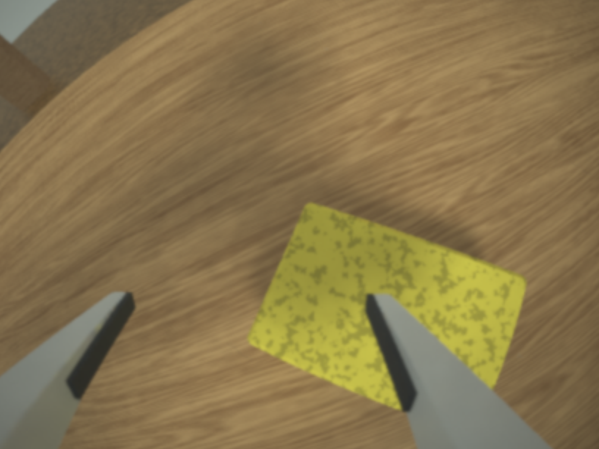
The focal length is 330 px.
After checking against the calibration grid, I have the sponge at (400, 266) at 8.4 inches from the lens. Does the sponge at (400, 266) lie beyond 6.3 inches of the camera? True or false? True
